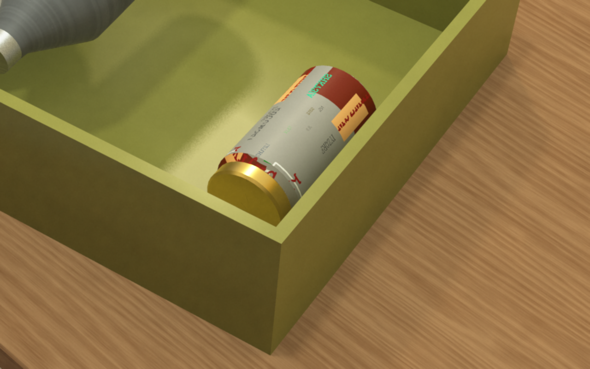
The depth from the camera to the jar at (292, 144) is 101.7 centimetres.
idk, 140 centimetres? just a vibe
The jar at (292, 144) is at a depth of 101.7 centimetres.
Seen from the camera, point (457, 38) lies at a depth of 105.2 centimetres.
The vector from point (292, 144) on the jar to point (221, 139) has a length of 11.6 centimetres.
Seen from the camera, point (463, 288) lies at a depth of 103.1 centimetres.
